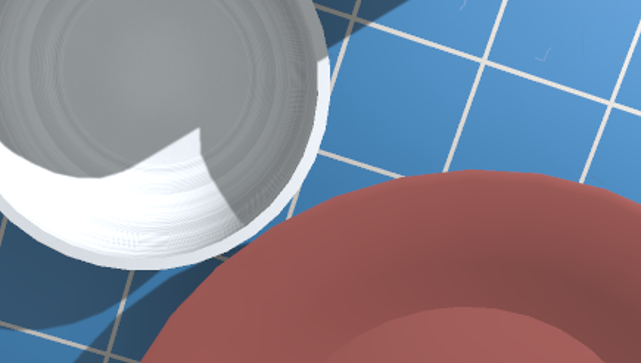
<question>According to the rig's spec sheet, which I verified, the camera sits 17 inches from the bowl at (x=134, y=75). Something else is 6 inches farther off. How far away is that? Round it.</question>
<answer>23 inches</answer>
